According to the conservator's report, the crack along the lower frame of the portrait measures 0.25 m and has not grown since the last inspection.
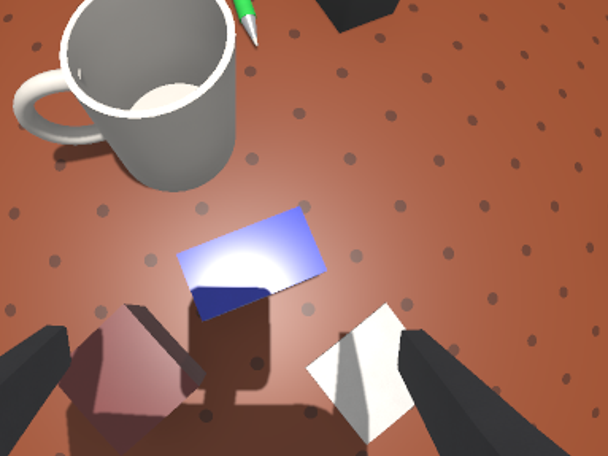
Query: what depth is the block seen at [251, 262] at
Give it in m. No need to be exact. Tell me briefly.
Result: About 0.23 m.
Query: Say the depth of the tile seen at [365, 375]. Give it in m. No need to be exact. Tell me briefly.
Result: About 0.25 m from the camera.
